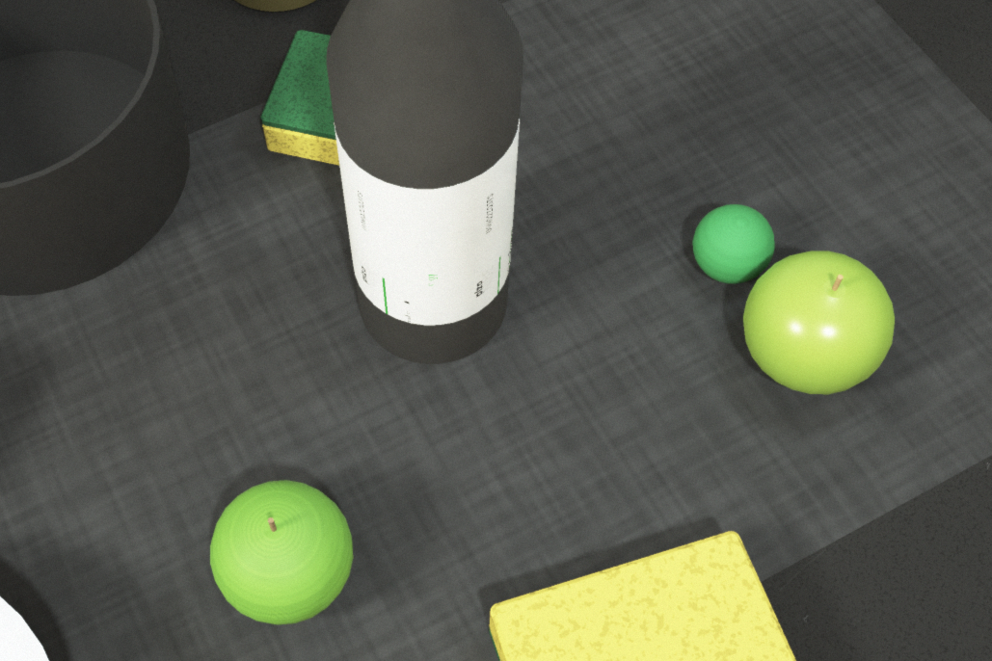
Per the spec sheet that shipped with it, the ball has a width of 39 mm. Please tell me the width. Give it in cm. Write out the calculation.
Physical size ~ 3.9 cm (from the question)
Answer: 3.9 cm
